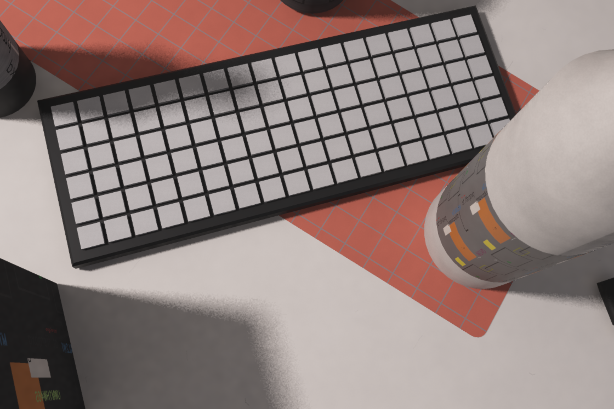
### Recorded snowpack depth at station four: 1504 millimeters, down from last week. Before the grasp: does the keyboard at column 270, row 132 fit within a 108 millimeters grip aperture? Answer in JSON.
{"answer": false}

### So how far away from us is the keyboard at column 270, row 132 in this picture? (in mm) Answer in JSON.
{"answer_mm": 532}

